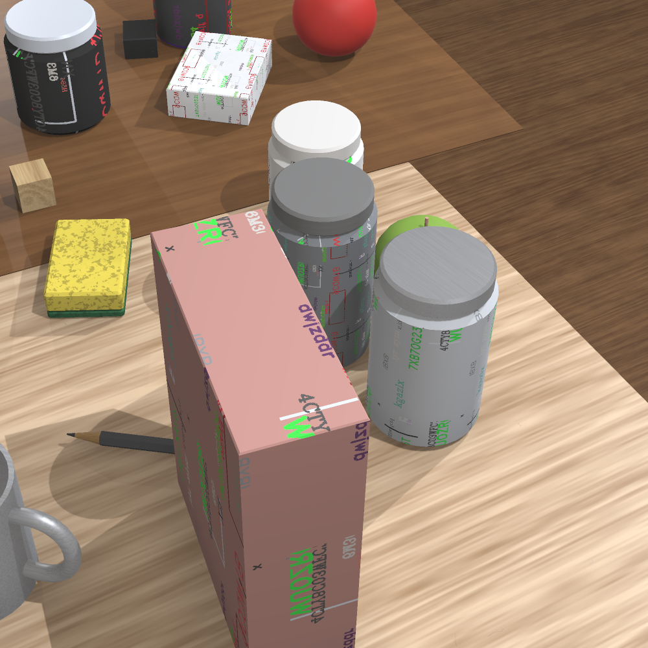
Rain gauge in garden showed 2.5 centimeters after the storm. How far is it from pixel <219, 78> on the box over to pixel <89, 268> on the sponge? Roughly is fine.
26 centimeters
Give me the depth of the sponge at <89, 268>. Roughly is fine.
86 centimeters
